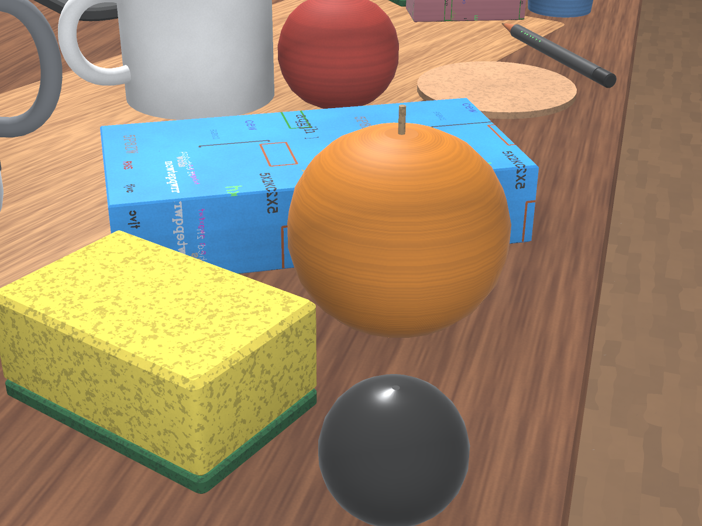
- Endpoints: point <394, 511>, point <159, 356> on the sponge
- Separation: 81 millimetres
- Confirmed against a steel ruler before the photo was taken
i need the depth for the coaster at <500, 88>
621 millimetres
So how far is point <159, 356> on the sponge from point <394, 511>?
81 millimetres
